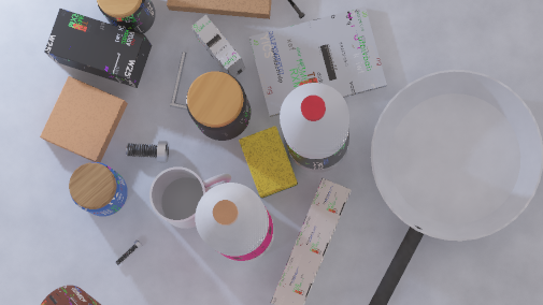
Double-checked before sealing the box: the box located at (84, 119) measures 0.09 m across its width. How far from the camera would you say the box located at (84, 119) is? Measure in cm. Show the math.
Real size: about 9.0 cm (your figure)
Opposite edges: (55, 106), (113, 133)
Apparent size = sqrt((113 - 55)^2 + (133 - 106)^2) = 64 px
Focal length: about 1450 px
Depth = focal length * real size / apparent size = 1450 * 9.0 / 64 = 203.9 cm
